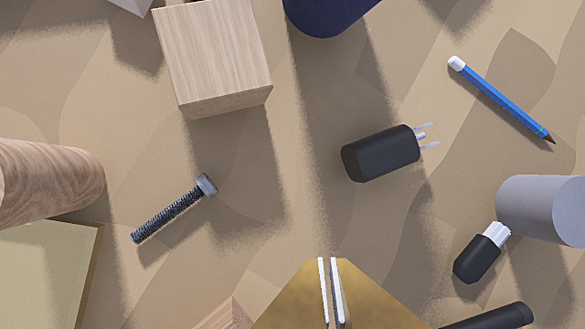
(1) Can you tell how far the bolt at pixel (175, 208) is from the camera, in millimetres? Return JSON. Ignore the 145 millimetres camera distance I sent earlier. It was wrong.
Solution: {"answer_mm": 191}
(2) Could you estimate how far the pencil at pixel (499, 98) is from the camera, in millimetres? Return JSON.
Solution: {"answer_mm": 236}
